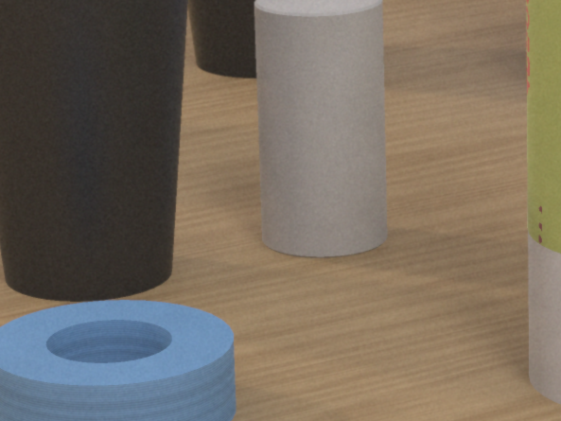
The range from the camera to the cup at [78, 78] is 30.4 inches.
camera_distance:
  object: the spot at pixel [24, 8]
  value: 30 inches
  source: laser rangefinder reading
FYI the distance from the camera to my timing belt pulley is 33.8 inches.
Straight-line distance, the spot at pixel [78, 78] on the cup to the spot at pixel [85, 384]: 4.7 inches.
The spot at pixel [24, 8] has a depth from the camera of 30 inches.
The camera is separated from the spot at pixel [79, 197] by 30.8 inches.
